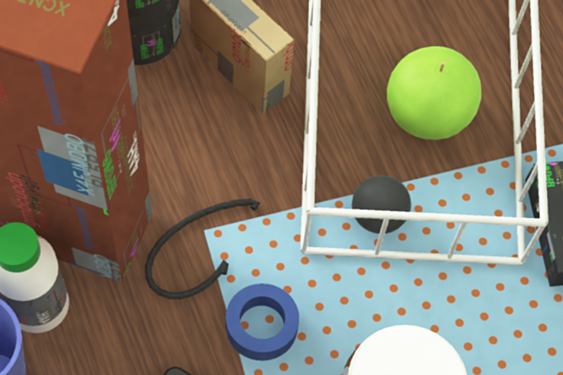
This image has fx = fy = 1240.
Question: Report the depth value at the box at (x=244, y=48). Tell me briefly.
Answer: Around 89.9 cm.

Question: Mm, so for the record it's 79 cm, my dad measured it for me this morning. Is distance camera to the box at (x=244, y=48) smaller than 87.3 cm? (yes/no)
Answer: yes

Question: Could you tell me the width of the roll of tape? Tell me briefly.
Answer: 4.5 cm wide.

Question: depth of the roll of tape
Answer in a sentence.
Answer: The camera is 77.3 cm from the roll of tape.

